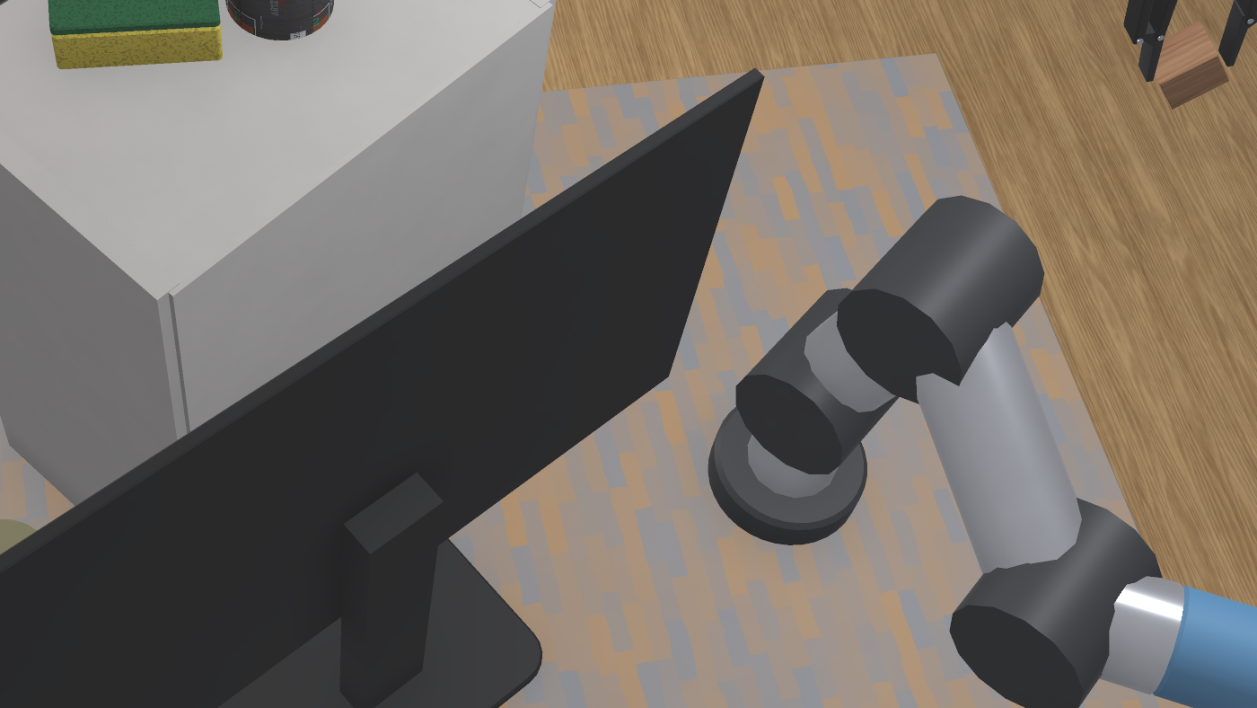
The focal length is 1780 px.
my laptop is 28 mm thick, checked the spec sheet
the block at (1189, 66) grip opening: 44 mm
